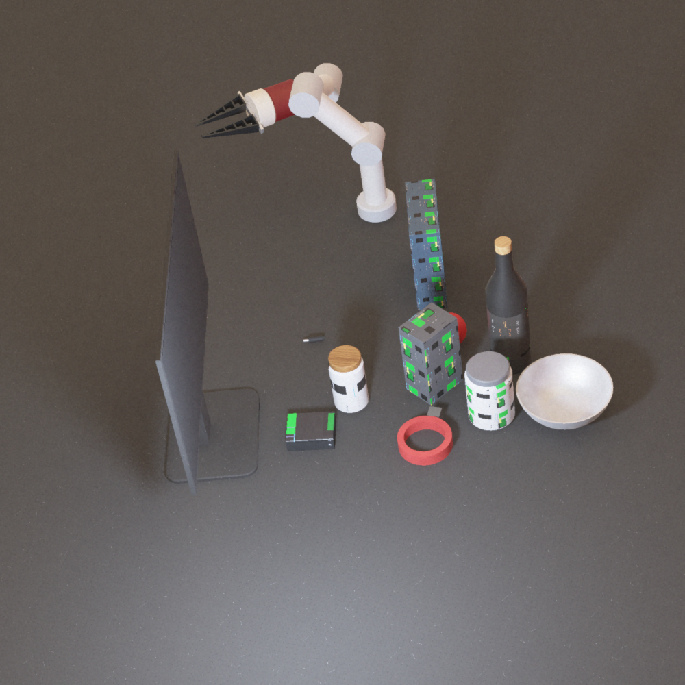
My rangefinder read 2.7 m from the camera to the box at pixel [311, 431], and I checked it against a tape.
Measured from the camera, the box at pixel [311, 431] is 2.7 m away.
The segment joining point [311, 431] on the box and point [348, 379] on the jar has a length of 0.1 m.
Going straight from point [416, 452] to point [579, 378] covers 0.3 m.
